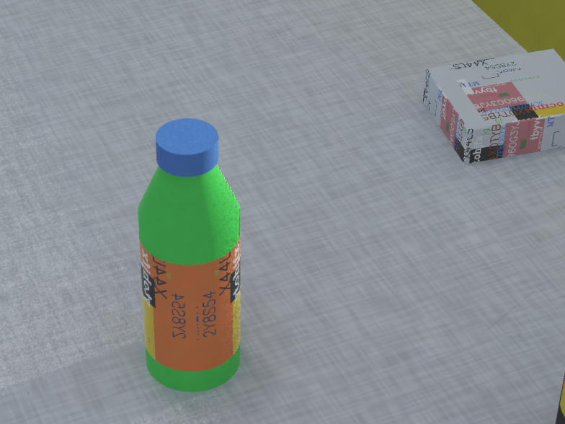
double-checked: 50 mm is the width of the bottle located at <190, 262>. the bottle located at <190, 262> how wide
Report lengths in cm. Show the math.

Real size = 5.0 cm (your figure)
There's nothing to calculate: the width is 5.0 cm.
